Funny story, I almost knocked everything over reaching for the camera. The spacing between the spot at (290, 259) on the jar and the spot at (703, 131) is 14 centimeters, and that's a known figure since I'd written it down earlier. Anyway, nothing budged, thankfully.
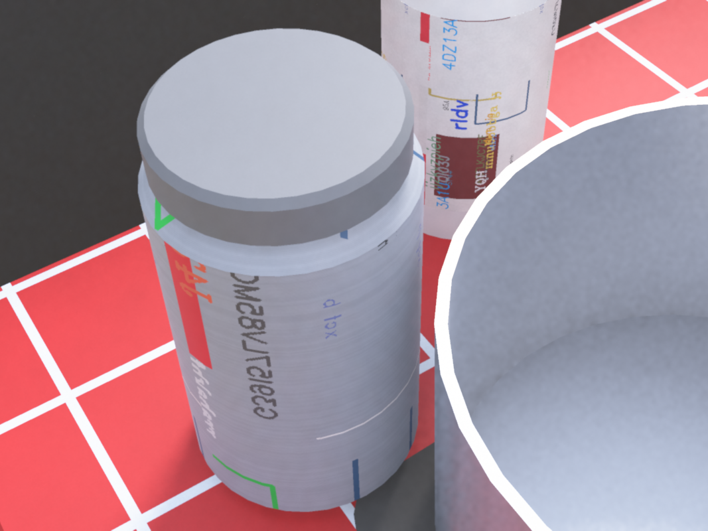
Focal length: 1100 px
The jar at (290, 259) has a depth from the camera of 25 centimeters.
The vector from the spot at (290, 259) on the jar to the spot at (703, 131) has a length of 14 centimeters.
